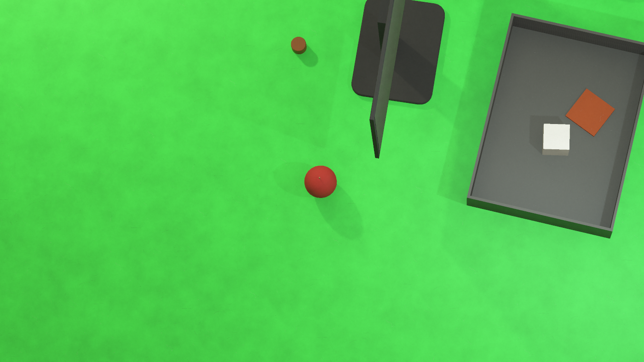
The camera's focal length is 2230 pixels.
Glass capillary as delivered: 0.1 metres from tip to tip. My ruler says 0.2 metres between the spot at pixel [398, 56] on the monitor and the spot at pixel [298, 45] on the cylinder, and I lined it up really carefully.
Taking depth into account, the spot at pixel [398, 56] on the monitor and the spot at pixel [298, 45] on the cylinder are 0.2 metres apart.
